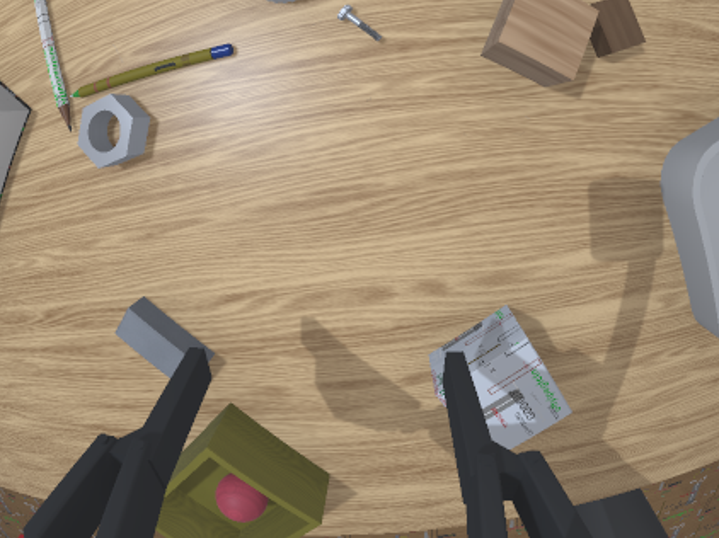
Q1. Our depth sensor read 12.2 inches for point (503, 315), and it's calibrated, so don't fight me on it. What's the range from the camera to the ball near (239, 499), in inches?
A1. 13.6 inches.

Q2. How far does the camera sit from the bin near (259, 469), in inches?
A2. 12.9 inches.

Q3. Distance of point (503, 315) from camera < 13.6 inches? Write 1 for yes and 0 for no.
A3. 1

